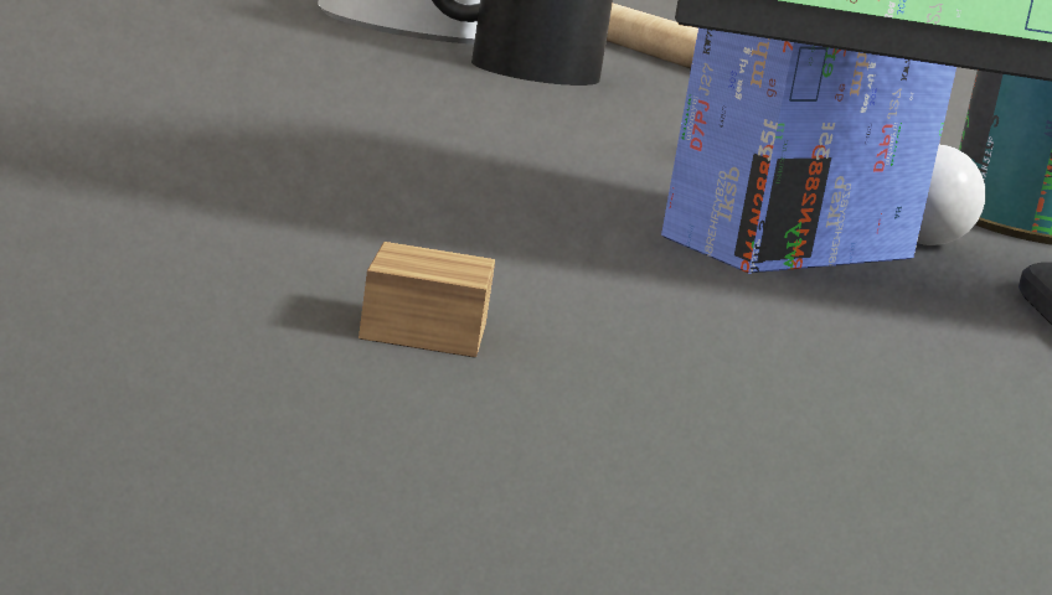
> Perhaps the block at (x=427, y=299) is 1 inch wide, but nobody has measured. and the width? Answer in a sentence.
It's about 1.3 inches across.
